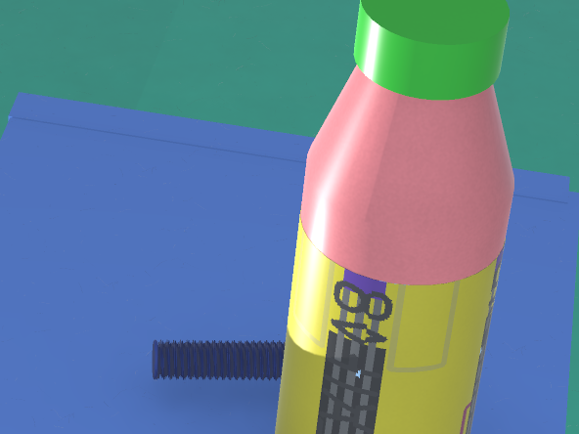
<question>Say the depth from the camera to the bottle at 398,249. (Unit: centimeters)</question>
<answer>47.4 centimeters</answer>
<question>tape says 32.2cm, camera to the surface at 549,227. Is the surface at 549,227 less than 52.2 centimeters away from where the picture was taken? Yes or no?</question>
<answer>yes</answer>
